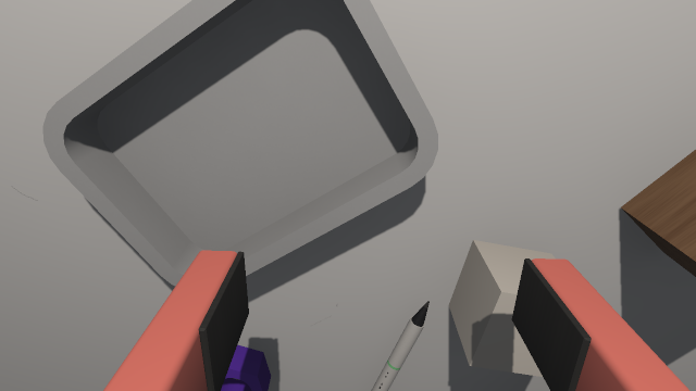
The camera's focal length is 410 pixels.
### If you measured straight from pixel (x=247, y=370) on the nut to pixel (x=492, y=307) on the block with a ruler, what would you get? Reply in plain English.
The 3D distance between pixel (x=247, y=370) on the nut and pixel (x=492, y=307) on the block comes to 13 cm.

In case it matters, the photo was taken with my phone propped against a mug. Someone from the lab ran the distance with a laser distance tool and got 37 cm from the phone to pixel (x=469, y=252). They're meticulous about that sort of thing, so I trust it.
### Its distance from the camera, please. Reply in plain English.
The distance between the lens and pixel (x=469, y=252) is 37 cm.

